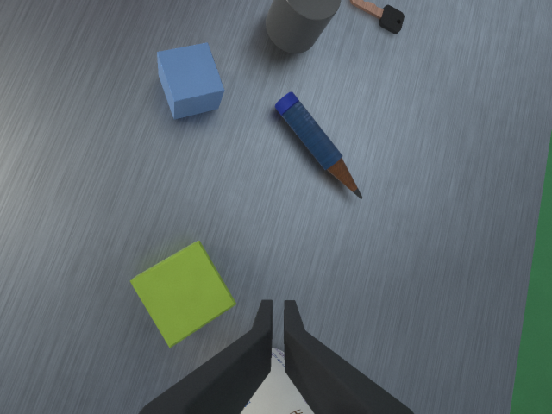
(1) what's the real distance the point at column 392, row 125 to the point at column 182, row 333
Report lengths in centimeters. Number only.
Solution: 22.5
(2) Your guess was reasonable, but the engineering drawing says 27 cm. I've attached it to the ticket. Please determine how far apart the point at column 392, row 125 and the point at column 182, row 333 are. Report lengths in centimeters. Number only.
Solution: 27
